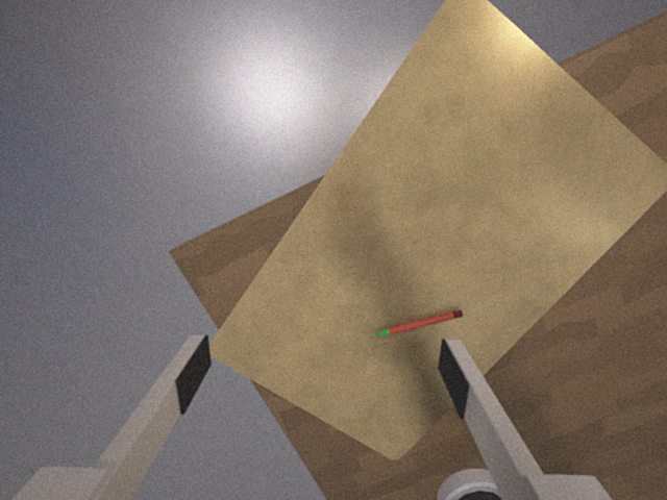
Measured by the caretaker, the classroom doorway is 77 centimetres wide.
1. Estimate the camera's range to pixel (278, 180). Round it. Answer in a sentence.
Pixel (278, 180) sits 120 centimetres from the camera.
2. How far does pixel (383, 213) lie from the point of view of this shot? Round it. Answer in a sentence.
The range from the camera to pixel (383, 213) is 33 centimetres.
